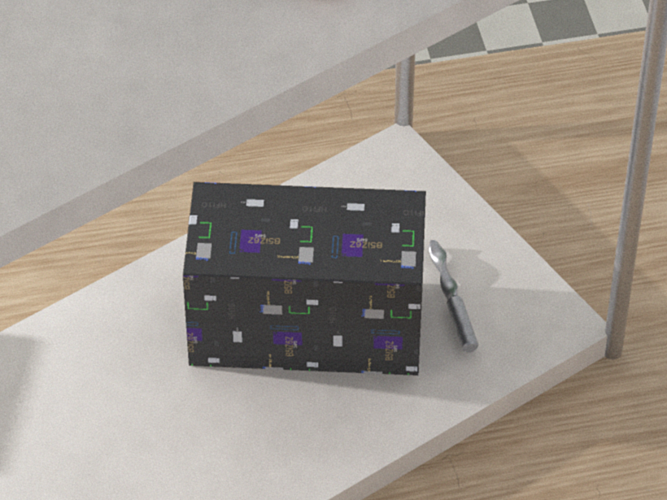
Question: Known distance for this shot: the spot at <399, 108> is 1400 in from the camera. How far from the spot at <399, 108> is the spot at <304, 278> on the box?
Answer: Roughly 7.6 in.

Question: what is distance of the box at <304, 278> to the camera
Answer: 49.8 in.

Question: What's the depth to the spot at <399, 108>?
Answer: 1400 in can't be right. It looks like about 56.1 in.

